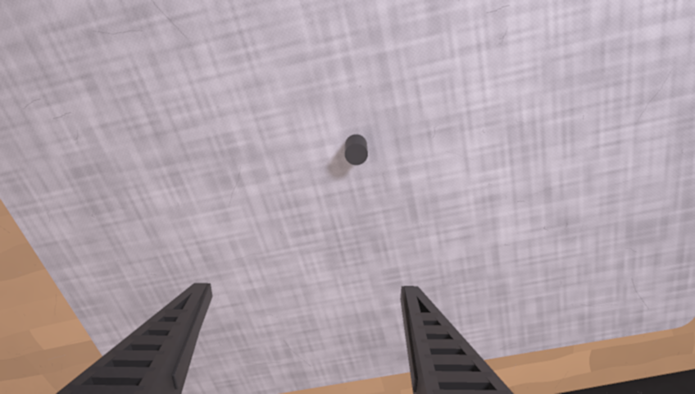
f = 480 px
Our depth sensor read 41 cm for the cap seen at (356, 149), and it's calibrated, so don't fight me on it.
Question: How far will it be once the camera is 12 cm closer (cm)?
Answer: 29 cm

